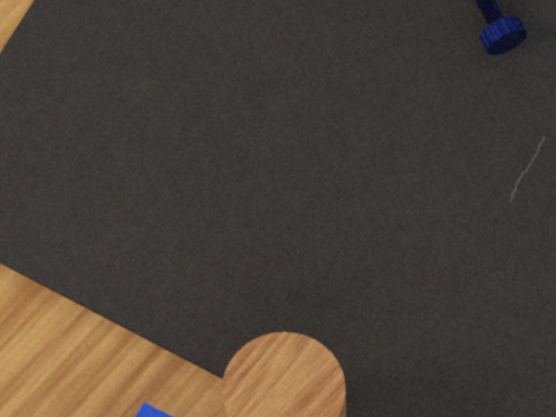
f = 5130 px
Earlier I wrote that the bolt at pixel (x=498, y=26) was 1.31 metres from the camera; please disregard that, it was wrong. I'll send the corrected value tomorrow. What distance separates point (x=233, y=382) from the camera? ~1.54 metres.
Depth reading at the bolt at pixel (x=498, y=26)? ~1.62 metres.
